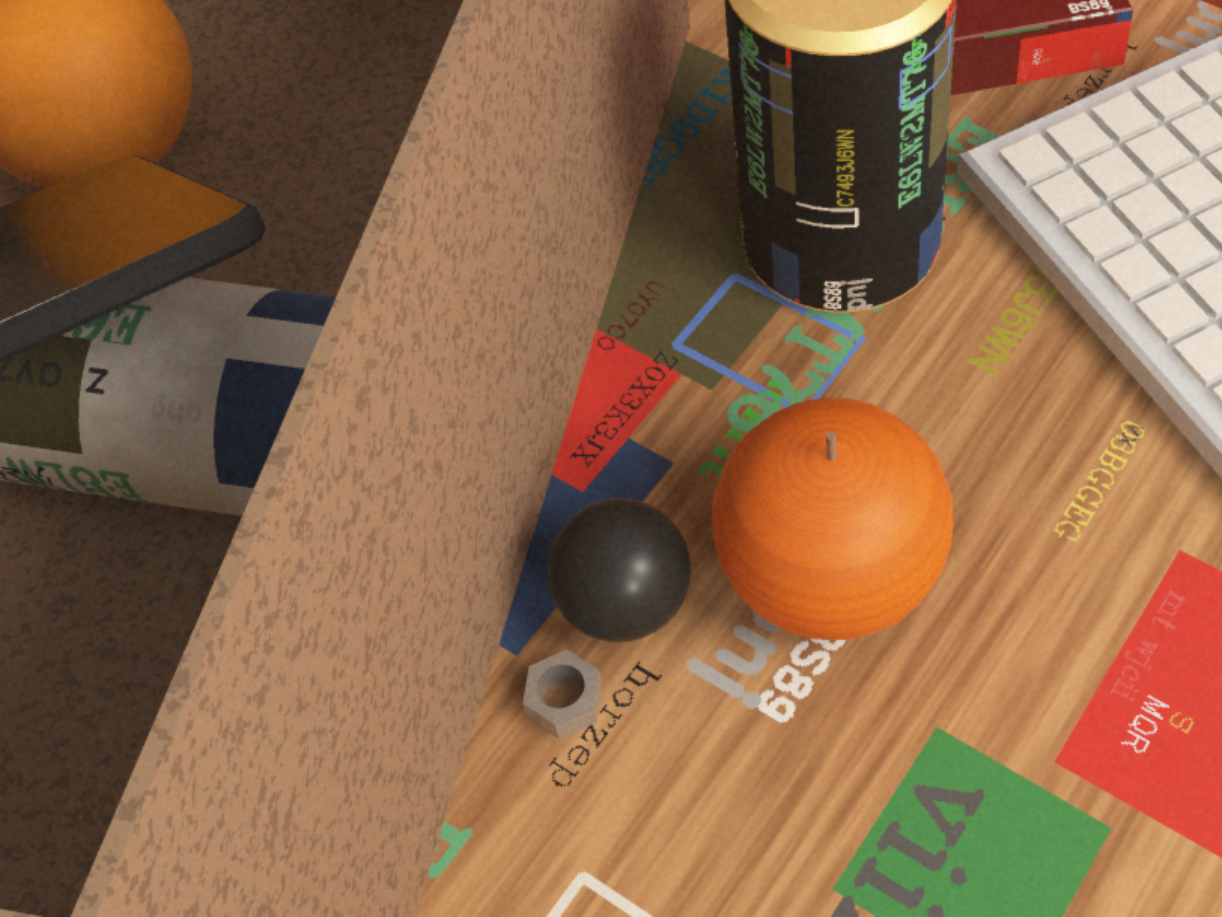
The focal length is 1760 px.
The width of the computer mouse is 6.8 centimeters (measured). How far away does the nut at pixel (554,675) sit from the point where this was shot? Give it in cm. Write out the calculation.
True span ≈ 2.2 cm
Edges: (525, 710), (599, 678)
Apparent span = √((599 - 525)² + (710 - 678)²) = 81 px
Distance from the camera = focal length × true span / apparent span = 1760 × 2.2 / 81 = 47.8 cm
